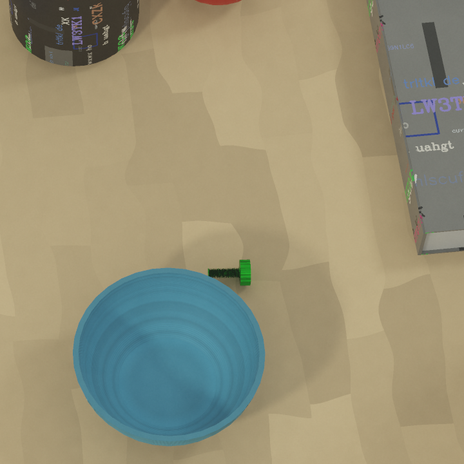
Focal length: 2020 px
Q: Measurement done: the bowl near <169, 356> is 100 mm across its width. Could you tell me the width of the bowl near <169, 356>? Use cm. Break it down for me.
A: Physical size ≈ 10.0 cm (from the question)
Answer: 10.0 cm
